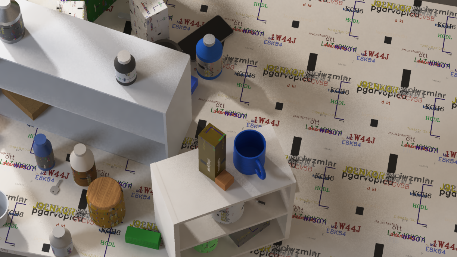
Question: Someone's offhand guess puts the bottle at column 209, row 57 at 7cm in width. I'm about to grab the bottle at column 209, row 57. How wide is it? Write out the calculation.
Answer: Distance from the camera ≈ 366.4 cm
Edge pixels: (196, 56), (222, 56)
Size in pixels = 222 - 196 = 26 px
Focal length ≈ 1450 px
Real size = distance from the camera · size in pixels / focal length = 366.4 · 26 / 1450 = 6.6 cm
